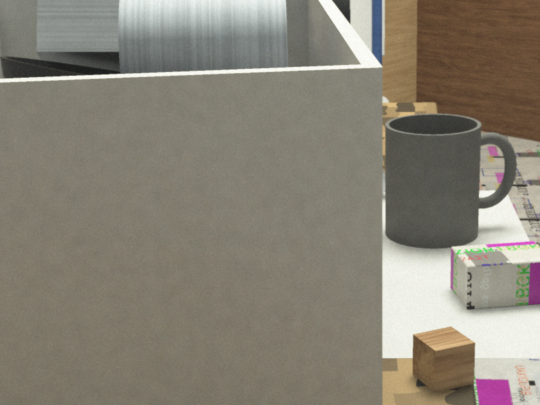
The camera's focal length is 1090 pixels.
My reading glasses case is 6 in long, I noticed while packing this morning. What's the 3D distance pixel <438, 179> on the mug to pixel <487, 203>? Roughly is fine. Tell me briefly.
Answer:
Around 3 in, point to point.
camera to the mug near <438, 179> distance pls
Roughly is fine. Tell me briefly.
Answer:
The camera is 35 in from the mug near <438, 179>.
